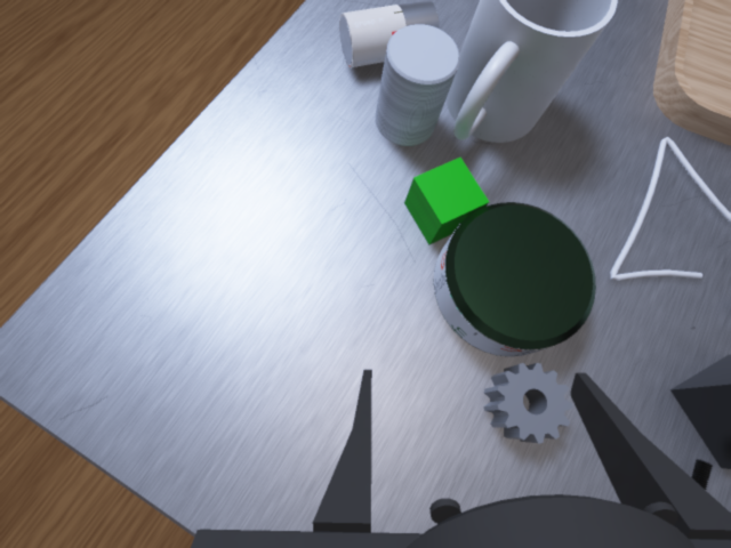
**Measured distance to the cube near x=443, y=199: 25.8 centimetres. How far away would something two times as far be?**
That comes to 51.6 centimetres.

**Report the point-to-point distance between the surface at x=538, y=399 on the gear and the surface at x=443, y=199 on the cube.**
It comes to 12.1 centimetres.

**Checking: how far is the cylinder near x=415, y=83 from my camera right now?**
The camera is 24.8 centimetres from the cylinder near x=415, y=83.

